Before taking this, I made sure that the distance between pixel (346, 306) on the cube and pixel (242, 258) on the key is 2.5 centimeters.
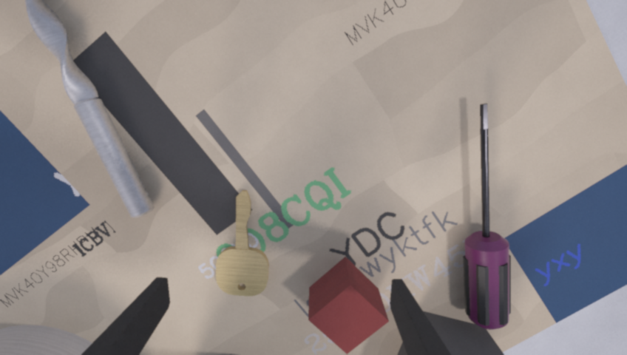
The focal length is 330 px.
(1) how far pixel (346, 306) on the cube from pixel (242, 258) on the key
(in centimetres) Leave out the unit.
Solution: 2.5
